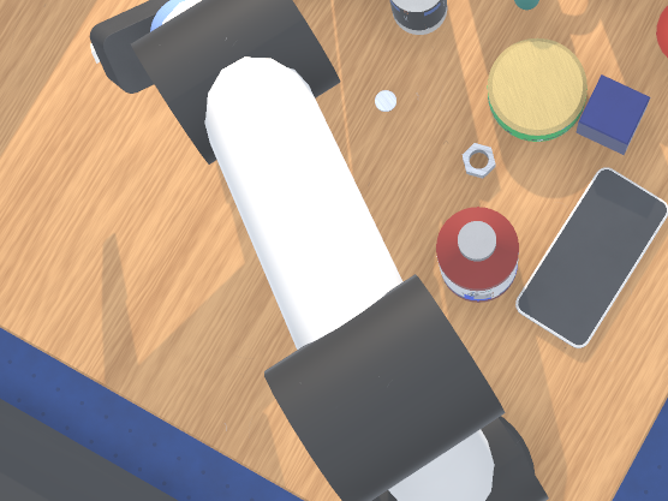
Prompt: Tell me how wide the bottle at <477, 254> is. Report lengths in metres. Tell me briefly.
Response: Around 0.06 m across.

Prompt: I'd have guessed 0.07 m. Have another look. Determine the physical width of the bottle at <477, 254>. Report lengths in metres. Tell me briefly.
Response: Approximately 0.06 m.

